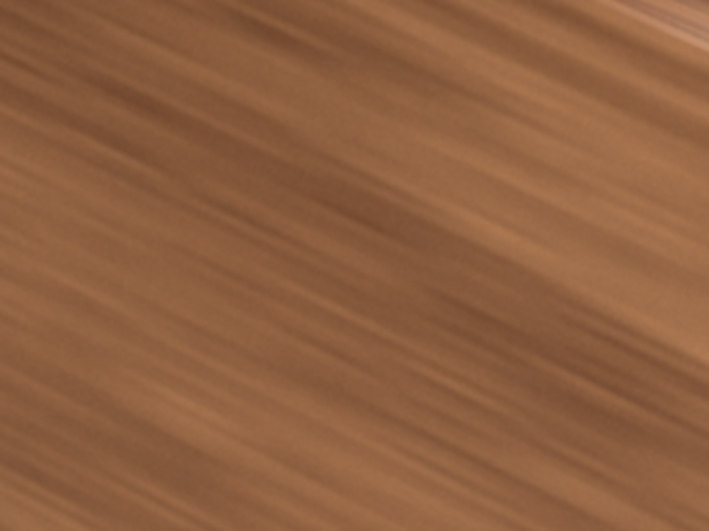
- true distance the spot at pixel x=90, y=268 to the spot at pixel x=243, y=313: 41 mm.
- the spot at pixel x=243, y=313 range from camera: 1103 mm.
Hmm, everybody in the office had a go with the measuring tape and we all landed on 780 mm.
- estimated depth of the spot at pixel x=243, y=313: 780 mm.
